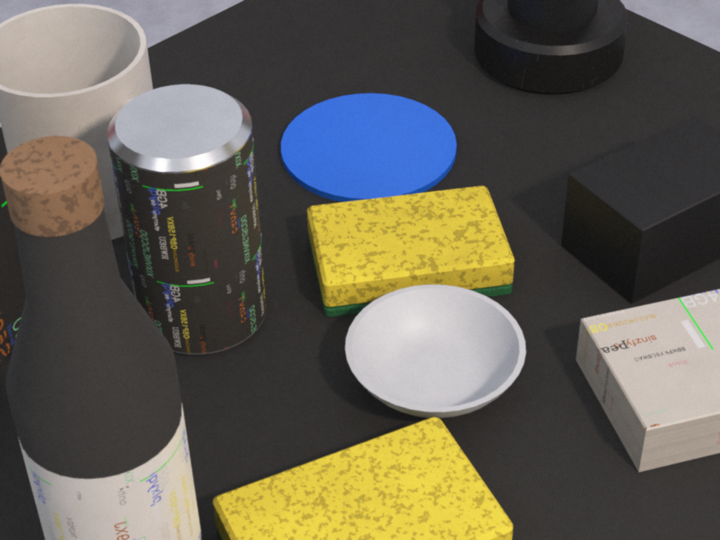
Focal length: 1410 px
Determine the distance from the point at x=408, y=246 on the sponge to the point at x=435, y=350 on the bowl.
6 cm.
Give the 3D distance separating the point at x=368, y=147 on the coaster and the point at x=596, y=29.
16 cm.
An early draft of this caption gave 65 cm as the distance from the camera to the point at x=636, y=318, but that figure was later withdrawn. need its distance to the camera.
67.5 cm.
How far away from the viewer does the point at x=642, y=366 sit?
65.2 cm.
